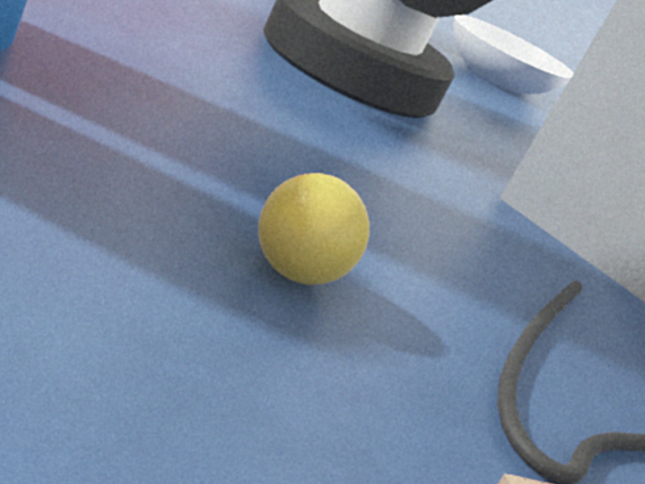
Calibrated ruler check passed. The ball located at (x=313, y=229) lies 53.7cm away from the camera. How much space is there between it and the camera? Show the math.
Depth ≈ 53.7 cm, as given
There's nothing to calculate: the depth is 53.7 cm.
